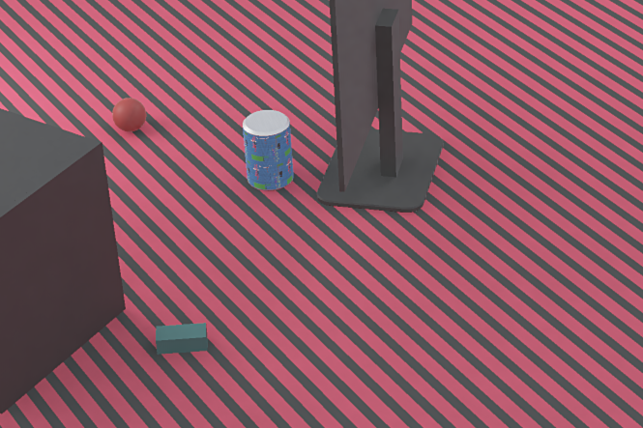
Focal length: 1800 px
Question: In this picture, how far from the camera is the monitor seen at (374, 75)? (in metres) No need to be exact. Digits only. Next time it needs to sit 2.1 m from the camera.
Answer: 2.7

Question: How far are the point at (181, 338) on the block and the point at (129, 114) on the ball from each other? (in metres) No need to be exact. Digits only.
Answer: 0.6

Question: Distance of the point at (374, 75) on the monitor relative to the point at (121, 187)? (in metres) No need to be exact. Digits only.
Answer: 0.5

